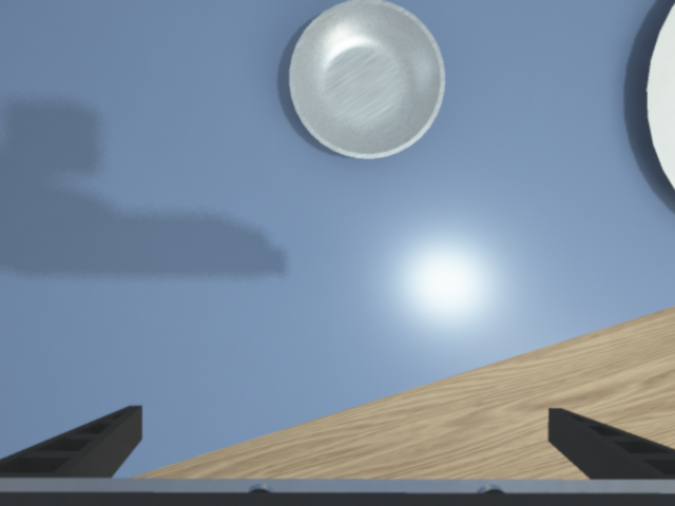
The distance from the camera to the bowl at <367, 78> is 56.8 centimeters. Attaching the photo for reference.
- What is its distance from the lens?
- 56.8 centimeters
